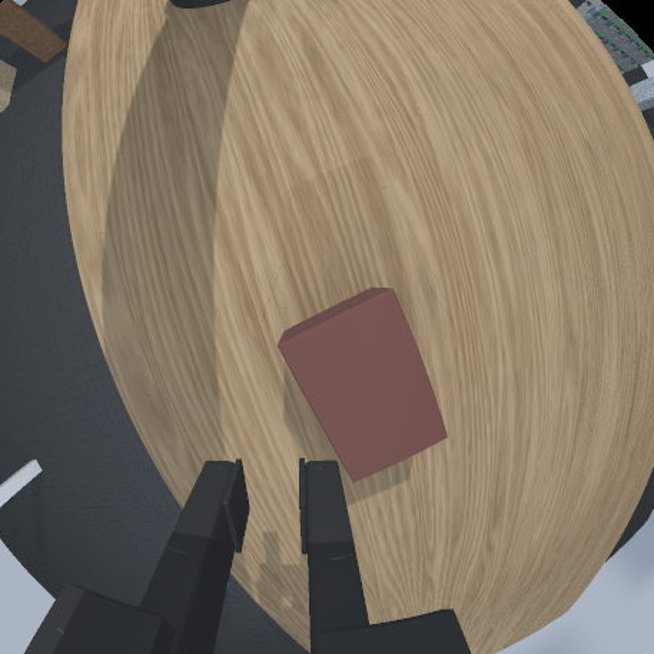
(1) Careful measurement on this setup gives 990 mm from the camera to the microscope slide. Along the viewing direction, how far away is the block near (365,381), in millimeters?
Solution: 127 mm.
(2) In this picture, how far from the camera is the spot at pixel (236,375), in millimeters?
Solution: 166 mm.
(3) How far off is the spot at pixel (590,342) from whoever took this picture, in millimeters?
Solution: 183 mm.
